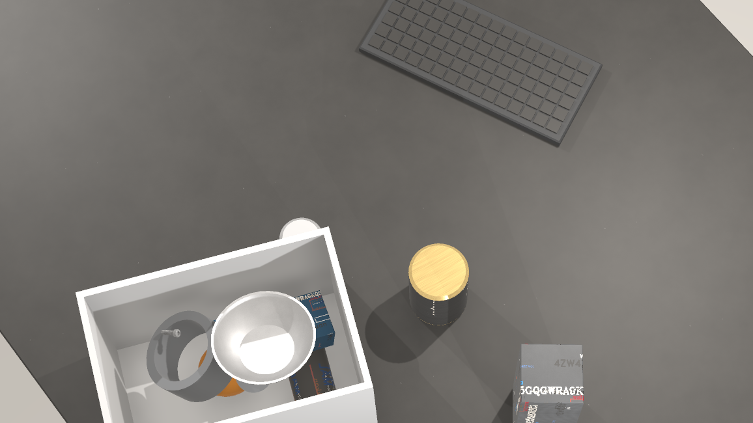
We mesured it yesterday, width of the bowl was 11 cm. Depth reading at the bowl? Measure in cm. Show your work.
Physical size = 11.0 cm (from the question)
Endpoints: (211, 337), (315, 337)
Size in pixels = 315 - 211 = 104 px
Focal length: about 1670 px
Depth = focal length * physical size / size in pixels = 1670 * 11.0 / 104 = 176.6 cm
